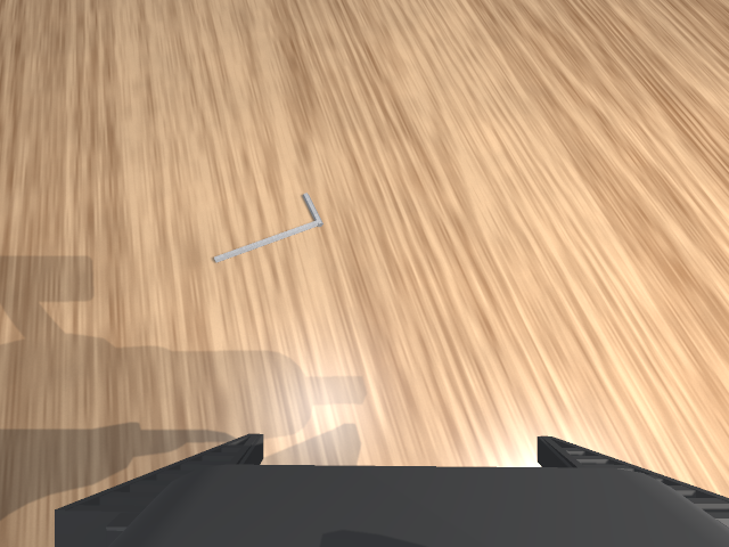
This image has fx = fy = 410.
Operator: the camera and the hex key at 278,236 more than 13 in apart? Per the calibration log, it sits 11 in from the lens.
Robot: no
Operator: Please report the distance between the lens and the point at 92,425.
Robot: 8.9 in
